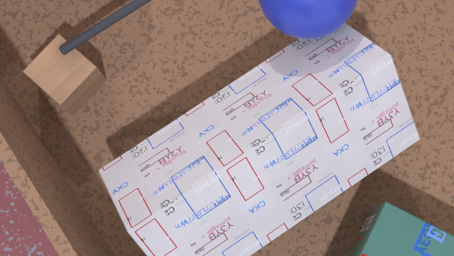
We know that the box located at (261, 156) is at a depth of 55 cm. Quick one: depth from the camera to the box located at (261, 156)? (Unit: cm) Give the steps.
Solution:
Depth ≈ 55.0 cm (given)
No estimate is needed, so the answer is 55.0 cm.
